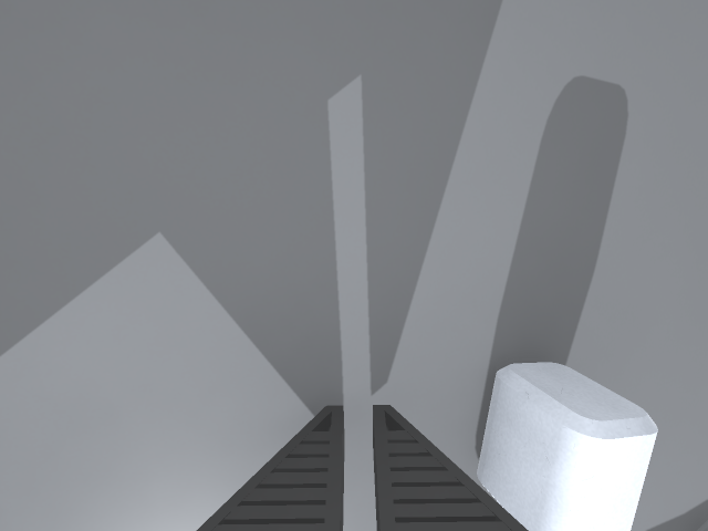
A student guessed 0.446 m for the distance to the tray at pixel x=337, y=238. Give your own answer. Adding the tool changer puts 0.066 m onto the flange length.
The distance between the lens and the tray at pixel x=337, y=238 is 0.1 m.
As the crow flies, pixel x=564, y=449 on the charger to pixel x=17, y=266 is 0.109 m.
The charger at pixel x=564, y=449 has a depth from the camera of 0.097 m.
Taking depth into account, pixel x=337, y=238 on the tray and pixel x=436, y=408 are 0.052 m apart.
